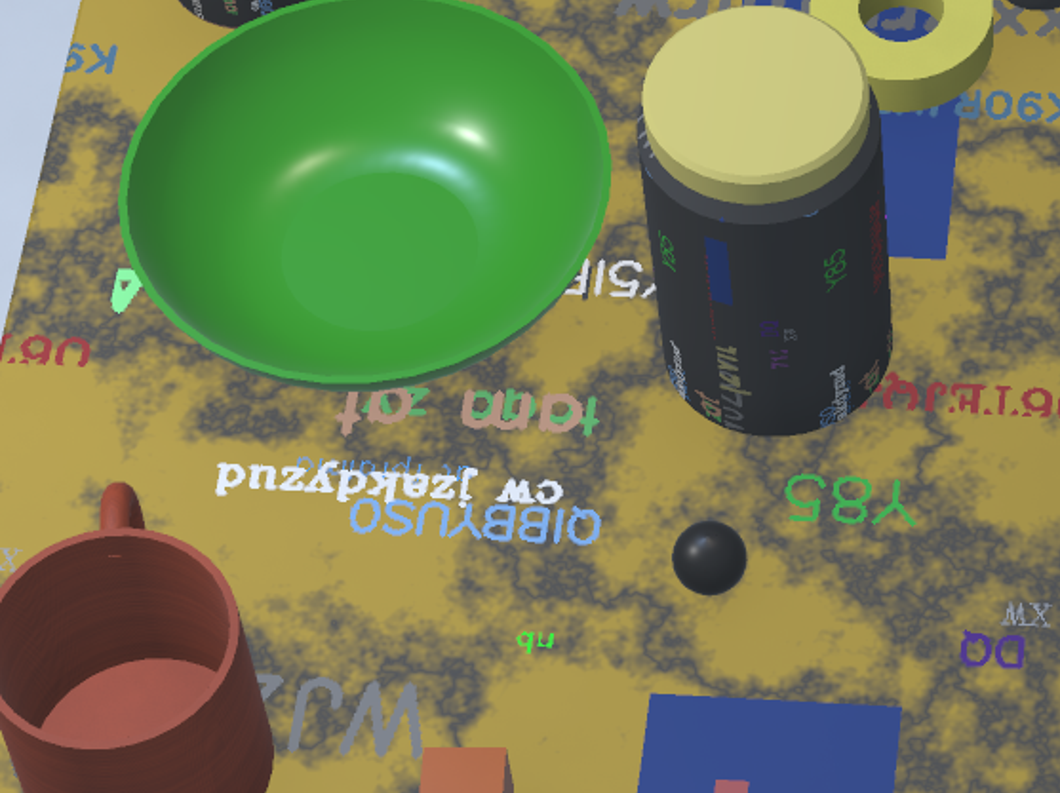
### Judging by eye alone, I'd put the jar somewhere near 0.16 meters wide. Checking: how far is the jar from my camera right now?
1.58 meters.

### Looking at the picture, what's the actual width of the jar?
0.08 meters.

